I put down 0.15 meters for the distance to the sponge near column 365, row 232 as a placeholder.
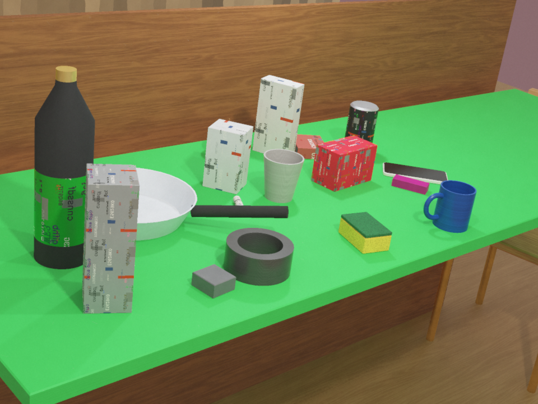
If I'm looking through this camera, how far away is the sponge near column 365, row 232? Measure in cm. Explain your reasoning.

True span ≈ 10.6 cm
Endpoints: (342, 214), (387, 250)
Span in pixels = √((387 − 342)² + (250 − 214)²) = 58 px
Focal length ≈ 830 px
Distance = focal length × true span ÷ span in pixels = 830 × 10.6 ÷ 58 = 151.7 cm
